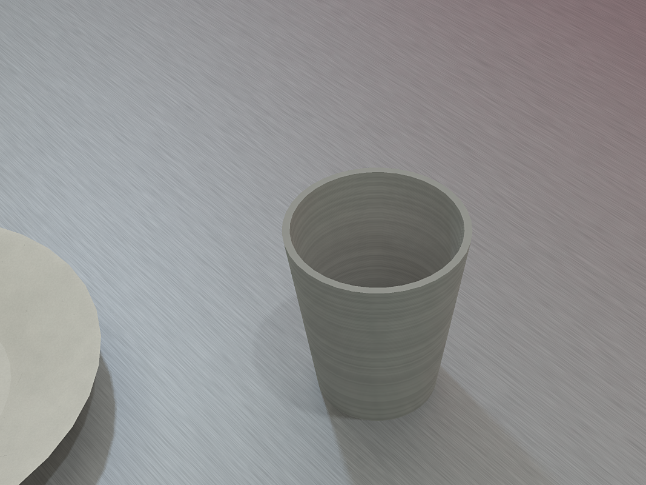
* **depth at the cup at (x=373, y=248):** 0.52 m.
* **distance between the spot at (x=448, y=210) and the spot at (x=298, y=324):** 0.103 m.
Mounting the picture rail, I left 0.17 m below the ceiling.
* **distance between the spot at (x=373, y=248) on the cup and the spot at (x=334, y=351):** 0.057 m.
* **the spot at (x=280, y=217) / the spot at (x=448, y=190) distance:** 0.14 m.
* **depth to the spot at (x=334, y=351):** 0.483 m.
